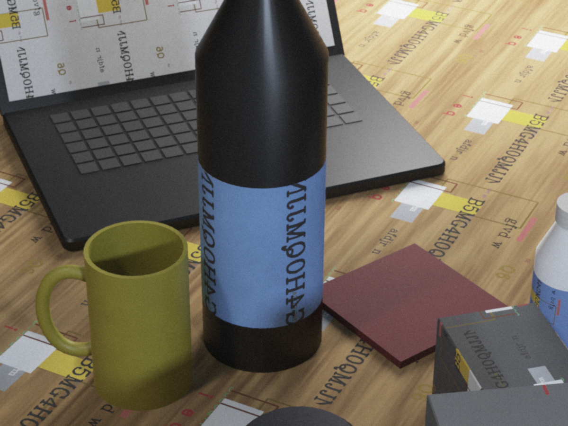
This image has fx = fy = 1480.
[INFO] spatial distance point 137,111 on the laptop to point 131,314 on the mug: 413 millimetres
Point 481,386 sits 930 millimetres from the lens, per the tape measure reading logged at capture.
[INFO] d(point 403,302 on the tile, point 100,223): 258 millimetres
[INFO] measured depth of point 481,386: 930 millimetres
